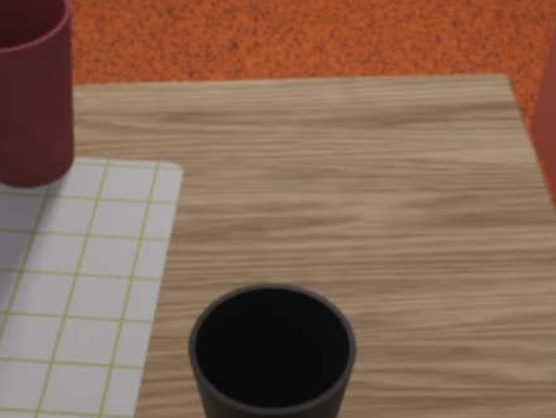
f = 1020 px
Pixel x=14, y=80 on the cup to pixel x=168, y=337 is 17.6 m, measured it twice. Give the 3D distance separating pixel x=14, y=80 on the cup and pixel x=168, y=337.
That 17.6 m doesn't fit this picture. I'd estimate 17.6 cm.
